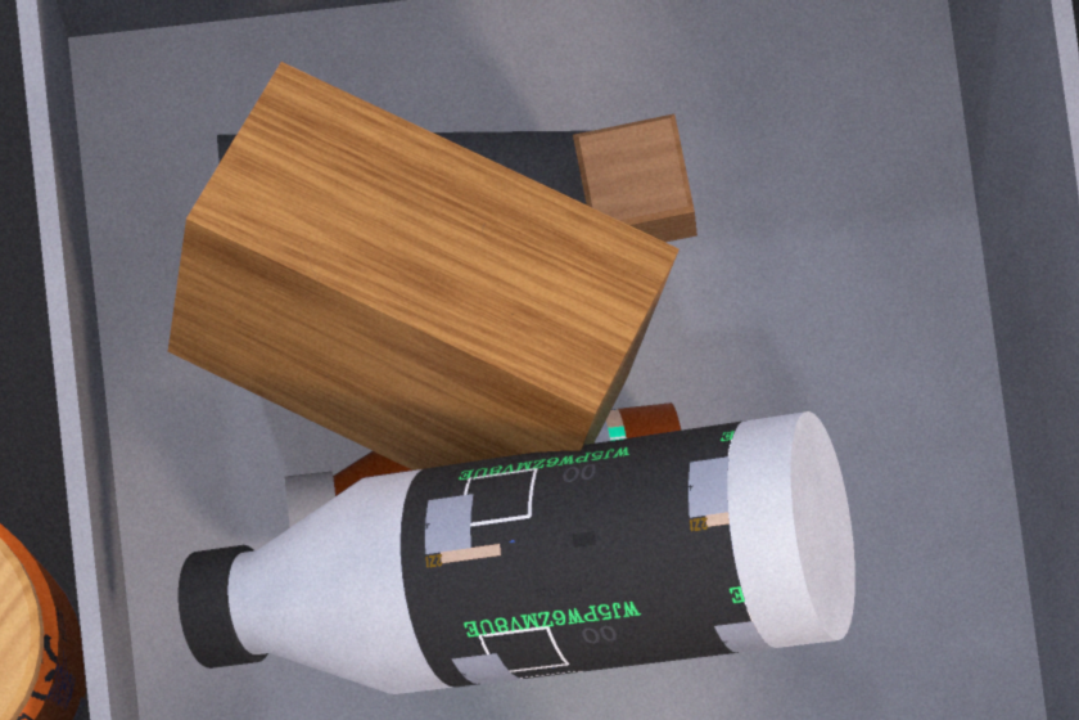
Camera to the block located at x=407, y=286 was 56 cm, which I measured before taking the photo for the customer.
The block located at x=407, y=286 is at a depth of 56 cm.
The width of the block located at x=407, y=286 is 7.9 cm.
